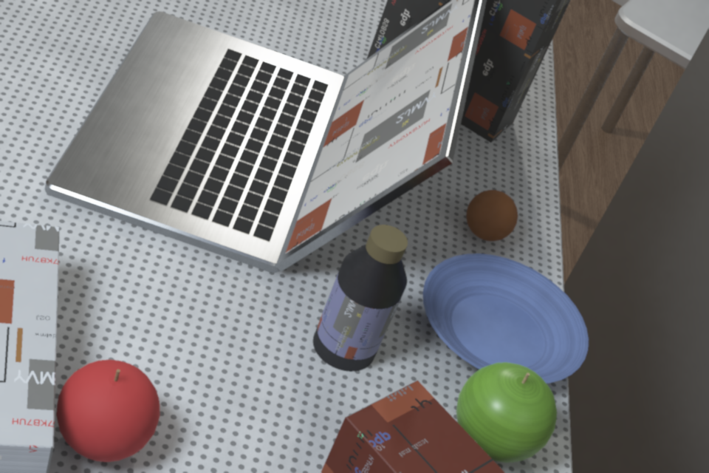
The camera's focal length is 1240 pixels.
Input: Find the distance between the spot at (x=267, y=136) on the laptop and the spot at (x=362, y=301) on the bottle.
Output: 28.9 cm
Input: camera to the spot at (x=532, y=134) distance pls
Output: 134.8 cm
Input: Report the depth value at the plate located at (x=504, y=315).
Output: 111.2 cm
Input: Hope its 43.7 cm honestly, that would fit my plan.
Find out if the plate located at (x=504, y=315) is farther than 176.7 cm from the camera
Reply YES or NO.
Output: NO
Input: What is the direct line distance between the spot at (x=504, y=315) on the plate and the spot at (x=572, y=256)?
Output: 142 cm
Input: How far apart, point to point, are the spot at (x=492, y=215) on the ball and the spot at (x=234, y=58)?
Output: 32.1 cm
